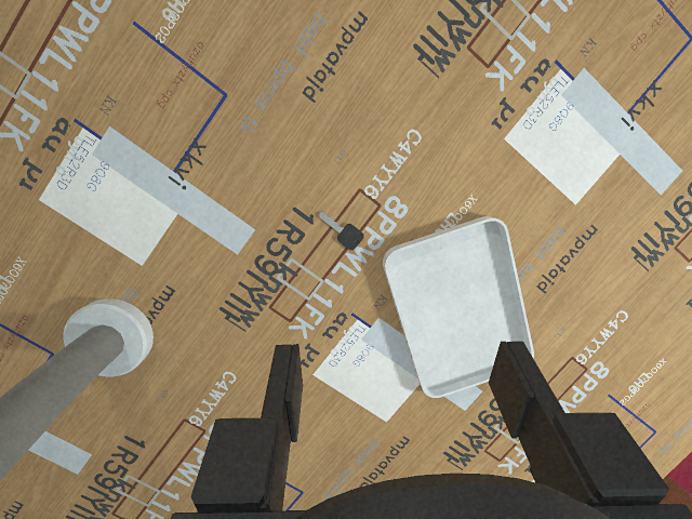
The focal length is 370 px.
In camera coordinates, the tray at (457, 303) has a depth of 17.9 inches.
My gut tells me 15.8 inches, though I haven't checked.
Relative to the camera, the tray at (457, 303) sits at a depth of 17.9 inches.
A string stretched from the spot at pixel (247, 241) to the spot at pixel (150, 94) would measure 7 inches.
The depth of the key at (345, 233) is 16.7 inches.
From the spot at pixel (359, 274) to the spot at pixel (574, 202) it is 10.7 inches.
